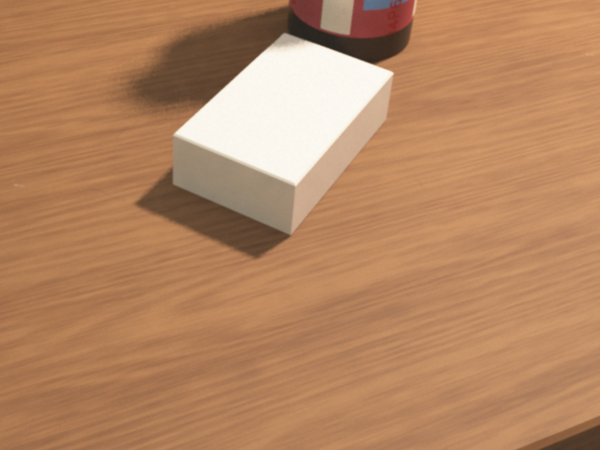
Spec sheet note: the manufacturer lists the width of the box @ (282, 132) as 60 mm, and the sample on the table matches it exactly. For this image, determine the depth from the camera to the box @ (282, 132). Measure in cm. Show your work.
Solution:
Physical size = 6.0 cm (from the question)
Opposite edges: (228, 83), (340, 175)
Size in pixels = sqrt((340 - 228)^2 + (175 - 83)^2) = 145 px
Focal length ≈ 1030 px
Depth = focal length * physical size / size in pixels = 1030 * 6.0 / 145 = 42.6 cm
